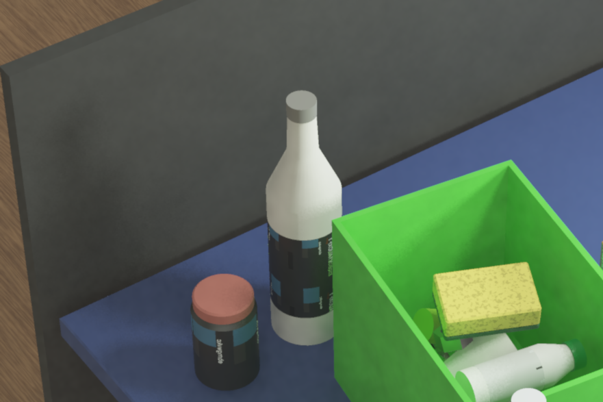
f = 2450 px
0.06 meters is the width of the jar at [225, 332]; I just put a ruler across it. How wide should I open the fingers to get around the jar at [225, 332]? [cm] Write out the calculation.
Real size = 6.0 cm (from the question)
So the width is 6.0 cm.
